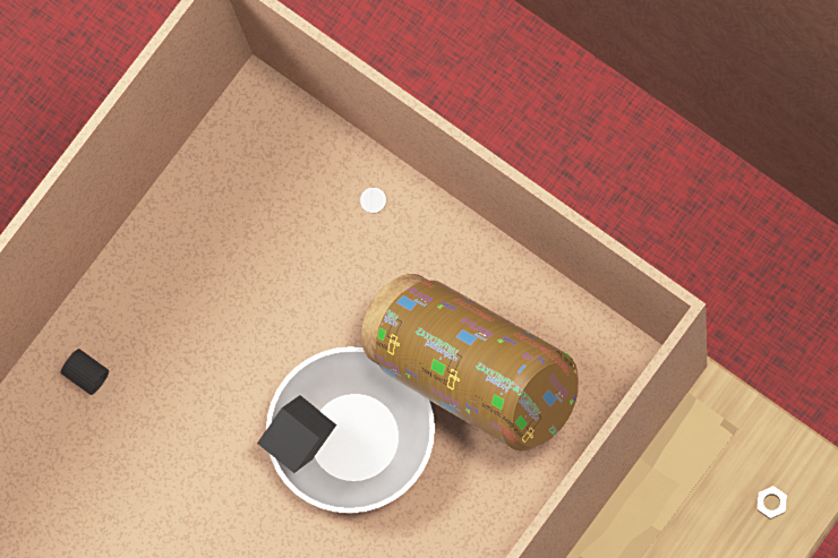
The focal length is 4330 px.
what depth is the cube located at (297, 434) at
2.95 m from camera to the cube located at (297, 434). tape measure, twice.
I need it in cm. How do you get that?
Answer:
Depth = 295.0 cm (given)
Answer: 295.0 cm
